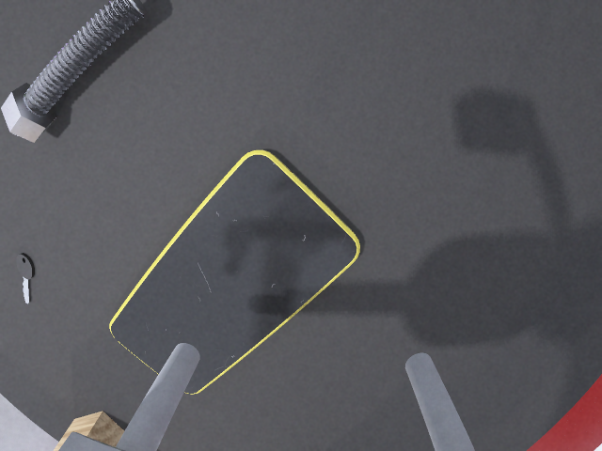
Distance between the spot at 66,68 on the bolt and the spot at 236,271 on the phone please As the crow flies, the spot at 66,68 on the bolt to the spot at 236,271 on the phone is 14 cm.
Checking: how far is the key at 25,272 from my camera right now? The camera is separated from the key at 25,272 by 16.1 cm.
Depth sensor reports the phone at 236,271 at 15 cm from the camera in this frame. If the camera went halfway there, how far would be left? That comes to 7.5 cm.
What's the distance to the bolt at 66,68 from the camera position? The bolt at 66,68 is at a depth of 10.8 cm.
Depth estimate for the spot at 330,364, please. The range from the camera to the spot at 330,364 is 17.5 cm.
